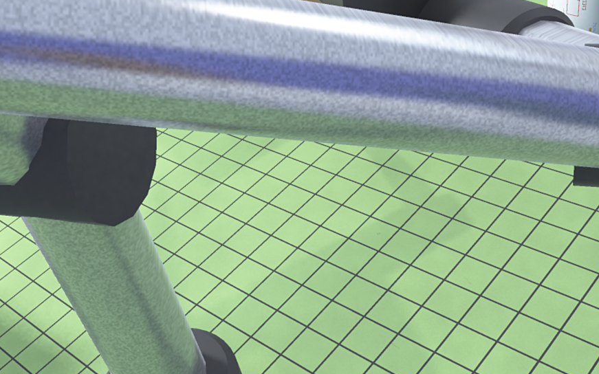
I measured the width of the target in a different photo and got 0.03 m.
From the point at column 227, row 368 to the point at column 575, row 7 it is 0.364 m.
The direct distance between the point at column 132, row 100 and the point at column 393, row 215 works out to 0.283 m.
